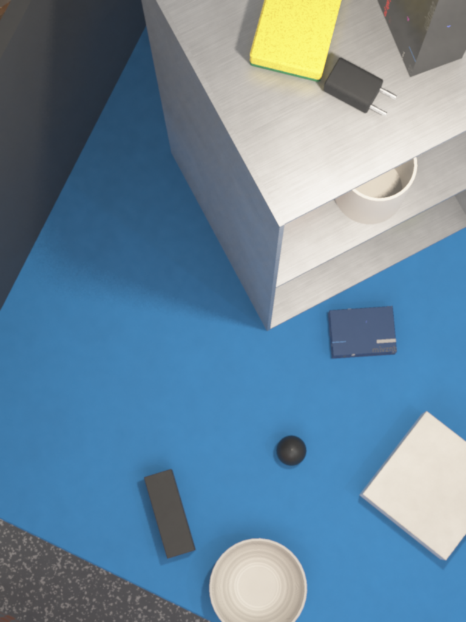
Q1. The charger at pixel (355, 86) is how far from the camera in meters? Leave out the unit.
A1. 1.135

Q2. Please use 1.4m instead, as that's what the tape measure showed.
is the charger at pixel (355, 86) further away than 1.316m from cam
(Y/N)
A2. Y

